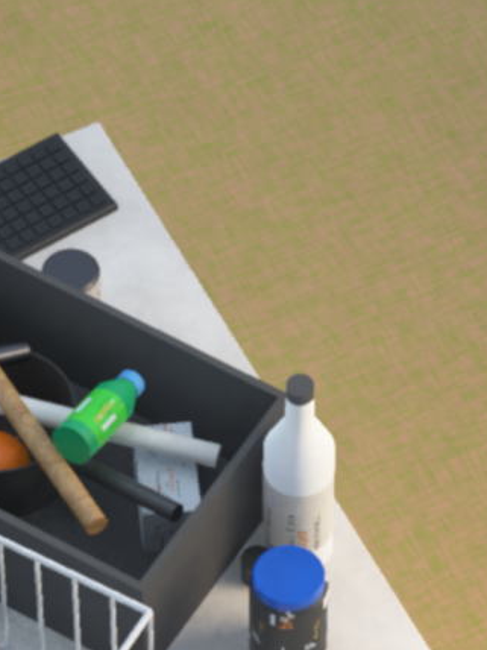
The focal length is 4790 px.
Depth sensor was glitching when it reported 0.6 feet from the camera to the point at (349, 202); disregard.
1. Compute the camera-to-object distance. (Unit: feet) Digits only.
20.9
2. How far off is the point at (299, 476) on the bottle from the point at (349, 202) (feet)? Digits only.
4.3
